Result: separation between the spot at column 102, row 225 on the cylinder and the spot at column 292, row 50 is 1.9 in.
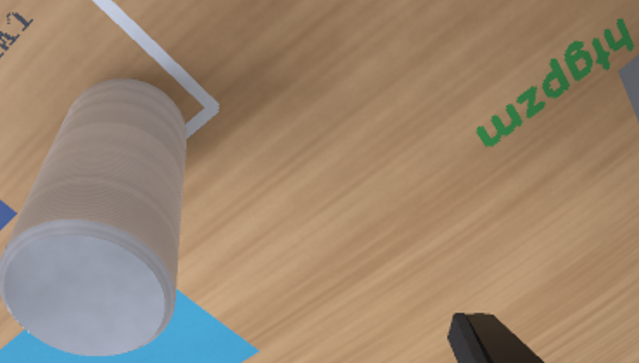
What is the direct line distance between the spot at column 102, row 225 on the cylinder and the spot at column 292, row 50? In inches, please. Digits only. 1.9
